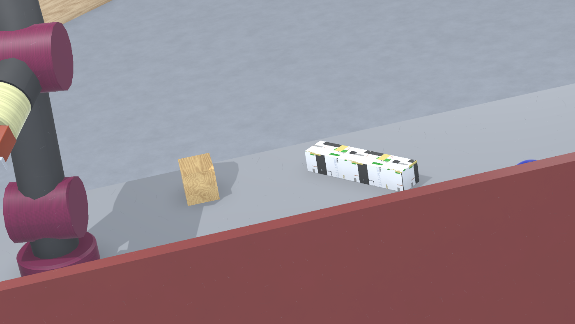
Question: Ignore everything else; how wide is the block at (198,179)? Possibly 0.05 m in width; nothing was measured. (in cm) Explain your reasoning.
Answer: Distance from the camera ≈ 217.8 cm
Endpoints: (182, 182), (215, 175)
Span in pixels = √((215 − 182)² + (182 − 175)²) = 34 px
Focal length ≈ 1370 px
Physical span = distance from the camera × span in pixels ÷ focal length = 217.8 × 34 ÷ 1370 = 5.4 cm
